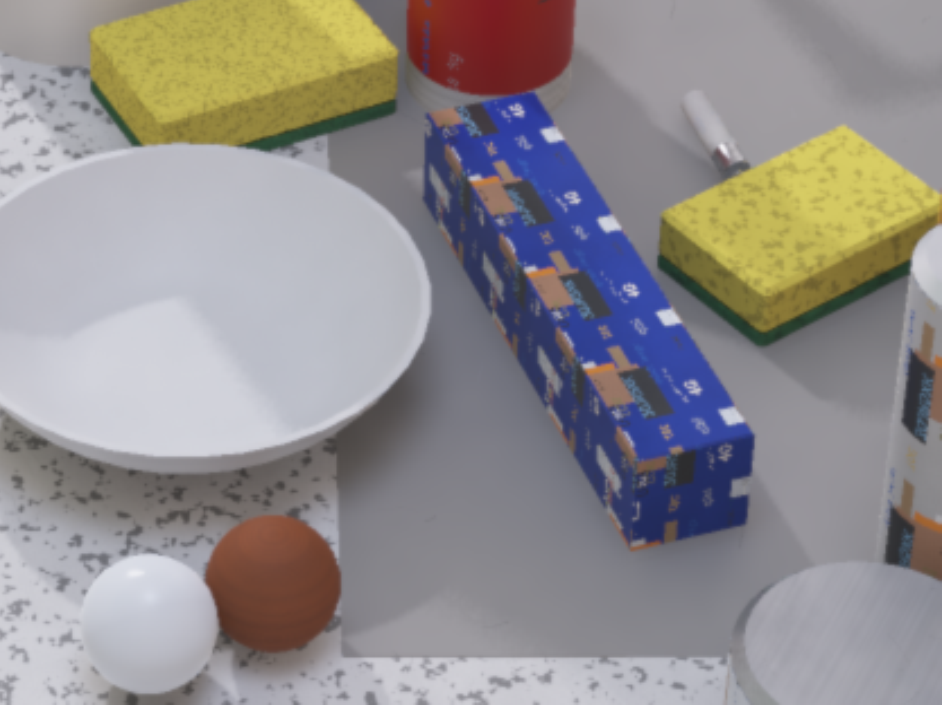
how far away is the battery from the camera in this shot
around 1.61 m
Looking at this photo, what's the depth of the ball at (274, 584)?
around 1.39 m
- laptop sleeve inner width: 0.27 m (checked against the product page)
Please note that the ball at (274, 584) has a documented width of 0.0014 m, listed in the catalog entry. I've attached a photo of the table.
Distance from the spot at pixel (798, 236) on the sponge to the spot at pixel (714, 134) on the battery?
around 0.08 m
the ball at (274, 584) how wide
Roughly 0.04 m. The 0.0014 m figure must have the wrong number or unit.
